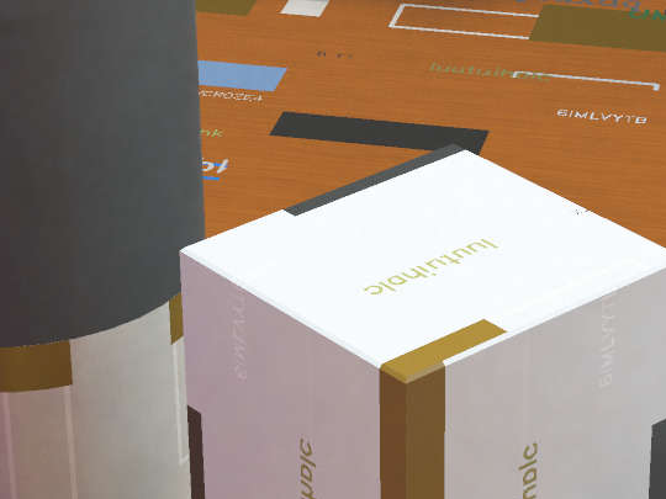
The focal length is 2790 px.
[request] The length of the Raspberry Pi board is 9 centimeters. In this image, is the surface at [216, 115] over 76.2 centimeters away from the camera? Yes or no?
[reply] Yes.
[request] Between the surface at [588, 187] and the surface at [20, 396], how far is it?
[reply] Approx. 43.5 centimeters.
